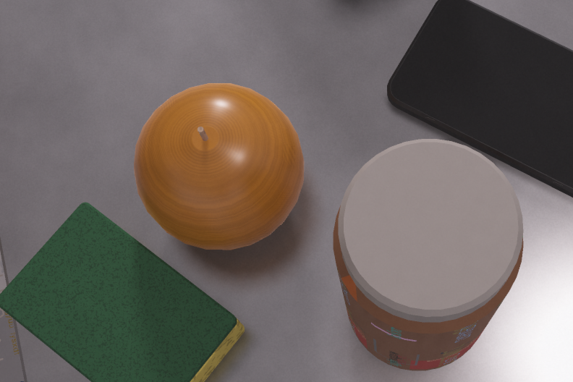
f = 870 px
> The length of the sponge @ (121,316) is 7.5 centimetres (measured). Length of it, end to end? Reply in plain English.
7.5 centimetres, as you mentioned.
